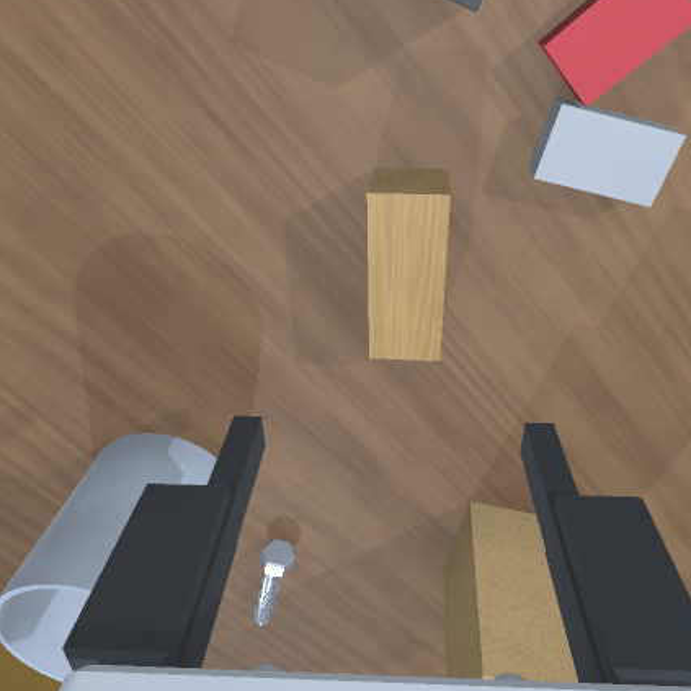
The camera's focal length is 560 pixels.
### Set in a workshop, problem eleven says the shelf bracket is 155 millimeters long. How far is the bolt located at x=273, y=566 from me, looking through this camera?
I'd estimate 355 millimeters.

